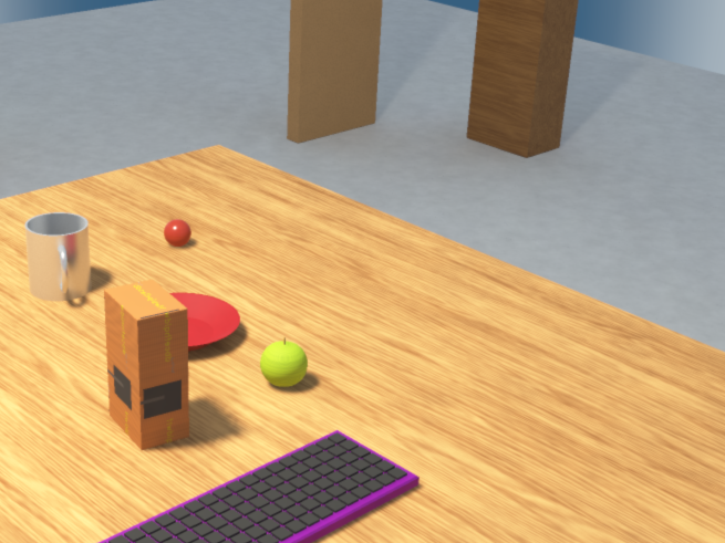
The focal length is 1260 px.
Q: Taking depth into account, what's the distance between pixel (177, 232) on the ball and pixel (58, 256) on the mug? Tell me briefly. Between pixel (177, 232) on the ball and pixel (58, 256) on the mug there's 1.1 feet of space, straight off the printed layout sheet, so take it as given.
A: The stated value is 1.1 feet.
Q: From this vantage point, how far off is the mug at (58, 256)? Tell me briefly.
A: The depth is 7.8 feet.
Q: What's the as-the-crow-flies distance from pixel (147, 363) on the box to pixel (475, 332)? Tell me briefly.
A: It comes to 2.4 feet.
